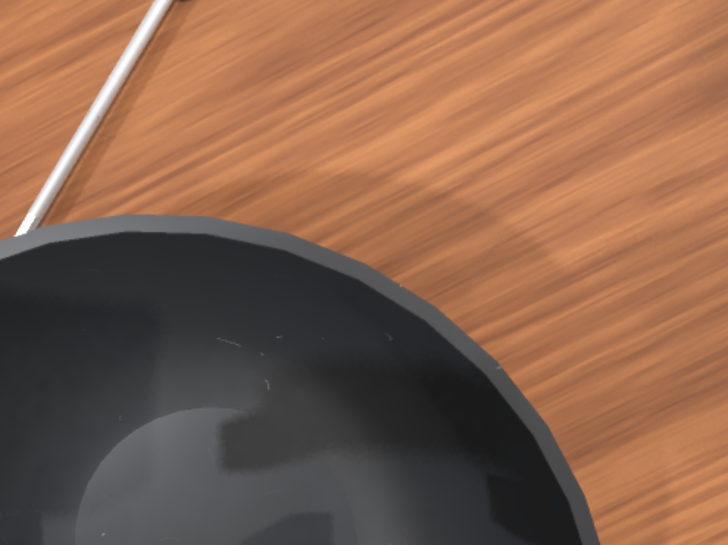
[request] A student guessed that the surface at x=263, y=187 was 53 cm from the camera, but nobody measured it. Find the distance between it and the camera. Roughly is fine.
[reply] It's roughly 15 cm from the lens.
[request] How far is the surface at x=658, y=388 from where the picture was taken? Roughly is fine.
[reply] It's roughly 16 cm from the lens.
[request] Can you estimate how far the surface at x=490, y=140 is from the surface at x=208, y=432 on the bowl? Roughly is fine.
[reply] I get 10 cm.
